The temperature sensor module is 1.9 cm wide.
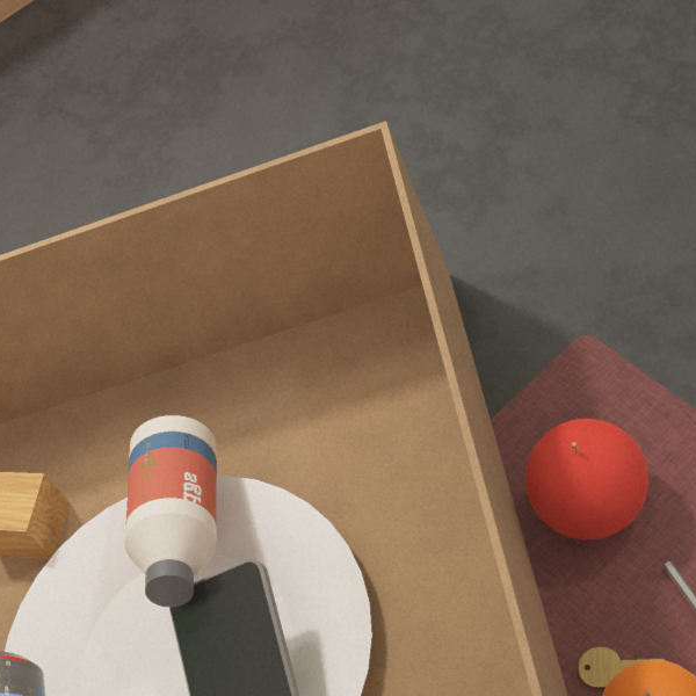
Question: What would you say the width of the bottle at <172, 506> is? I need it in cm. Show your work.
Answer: Depth ≈ 104.5 cm
Edge pixels: (127, 511), (216, 511)
Size in pixels = 216 − 127 = 89 px
Focal length ≈ 1650 px
True size = depth × size in pixels / focal length = 104.5 × 89 / 1650 = 5.6 cm
